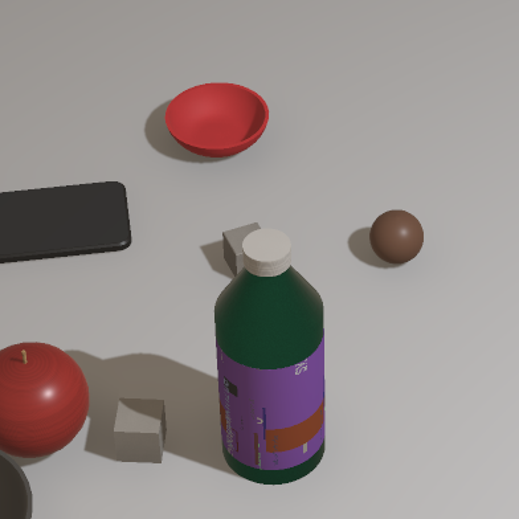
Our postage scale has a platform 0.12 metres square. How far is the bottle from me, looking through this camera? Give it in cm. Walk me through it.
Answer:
True size ~ 6.7 cm
Endpoints: (218, 356), (324, 355)
Size in pixels = sqrt((324 - 218)**2 + (356 - 355)**2) = 106 px
Focal length ~ 2140 px
Distance from the camera = focal length * true size / size in pixels = 2140 * 6.7 / 106 = 135.3 cm
